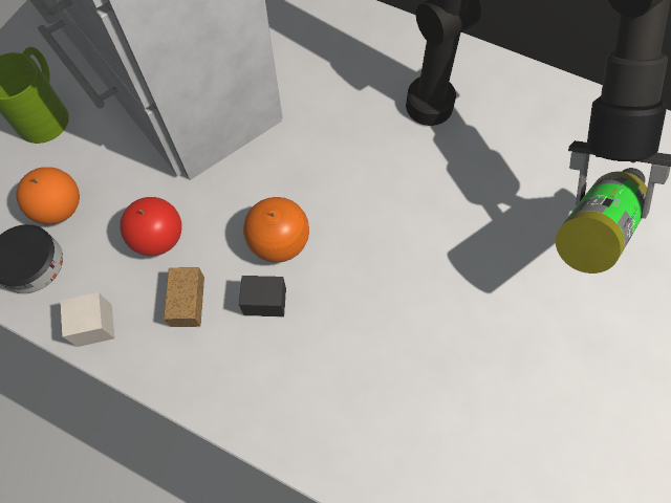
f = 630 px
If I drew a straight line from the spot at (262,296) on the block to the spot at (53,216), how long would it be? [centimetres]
29.4 centimetres
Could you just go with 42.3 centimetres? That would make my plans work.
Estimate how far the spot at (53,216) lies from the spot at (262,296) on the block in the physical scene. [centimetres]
29.4 centimetres
